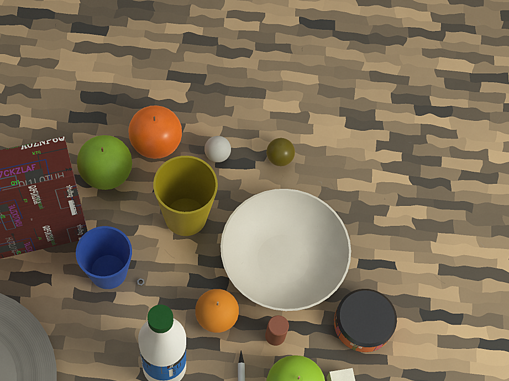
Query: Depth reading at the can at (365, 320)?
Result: approximately 1.355 m
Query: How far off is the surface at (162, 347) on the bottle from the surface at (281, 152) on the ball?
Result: approximately 0.391 m
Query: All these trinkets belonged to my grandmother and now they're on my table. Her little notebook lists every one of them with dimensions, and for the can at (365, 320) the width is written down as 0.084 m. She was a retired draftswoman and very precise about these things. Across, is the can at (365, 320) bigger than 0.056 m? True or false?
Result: true
